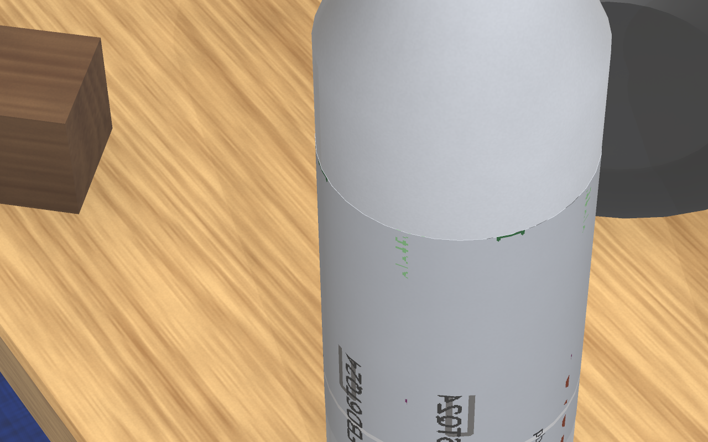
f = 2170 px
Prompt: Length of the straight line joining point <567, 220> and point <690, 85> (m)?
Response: about 0.255 m

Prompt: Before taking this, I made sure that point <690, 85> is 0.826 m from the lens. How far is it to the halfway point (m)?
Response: 0.413 m

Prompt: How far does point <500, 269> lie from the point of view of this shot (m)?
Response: about 0.577 m

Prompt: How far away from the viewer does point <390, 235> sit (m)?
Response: about 0.573 m

